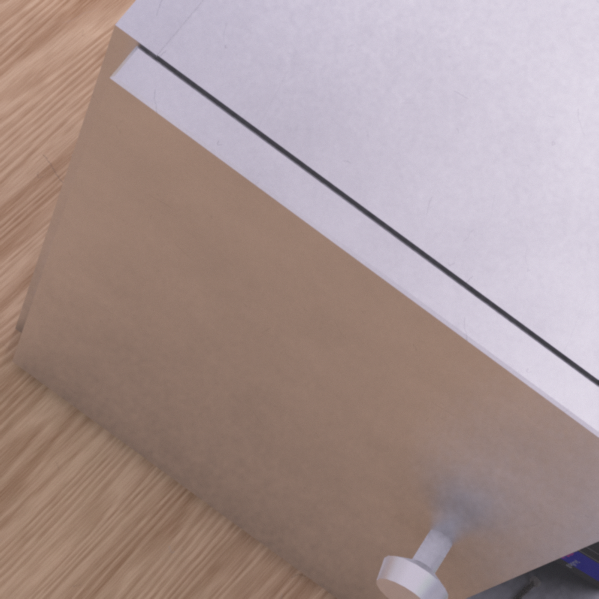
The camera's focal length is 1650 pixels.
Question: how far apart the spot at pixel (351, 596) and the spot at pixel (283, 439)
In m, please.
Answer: 0.138

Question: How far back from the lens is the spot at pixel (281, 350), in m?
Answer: 0.57

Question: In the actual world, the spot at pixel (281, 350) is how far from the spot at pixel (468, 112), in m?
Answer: 0.112

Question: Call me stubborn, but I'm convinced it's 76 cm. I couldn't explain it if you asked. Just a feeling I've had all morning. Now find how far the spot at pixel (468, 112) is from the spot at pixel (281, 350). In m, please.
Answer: 0.112

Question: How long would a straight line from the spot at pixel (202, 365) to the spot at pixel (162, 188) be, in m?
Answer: 0.118

